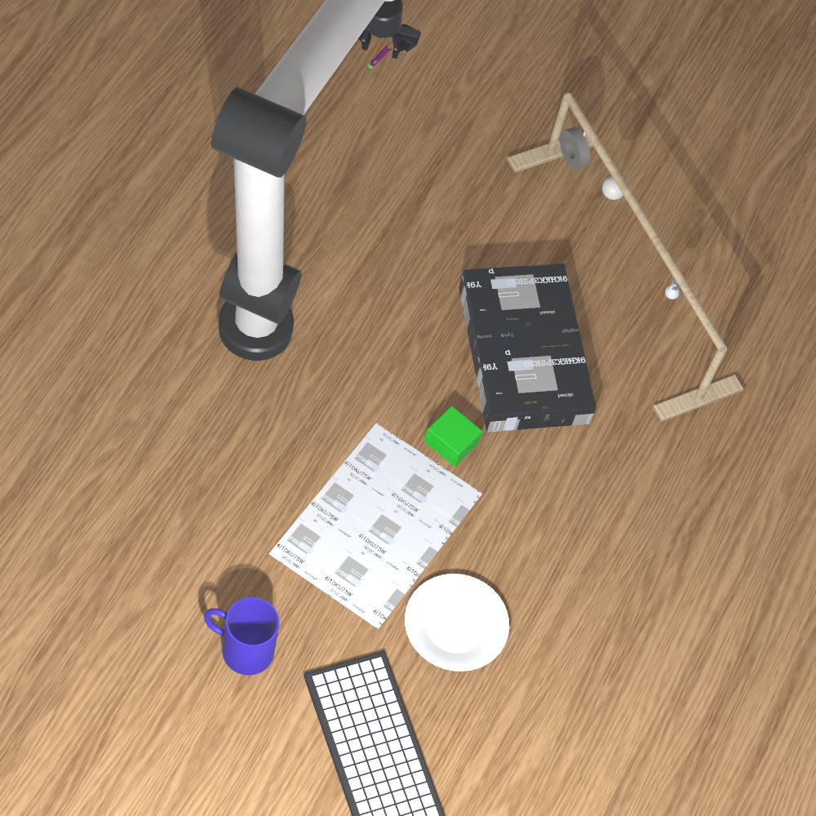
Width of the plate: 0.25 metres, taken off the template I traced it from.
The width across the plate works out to 0.25 metres.
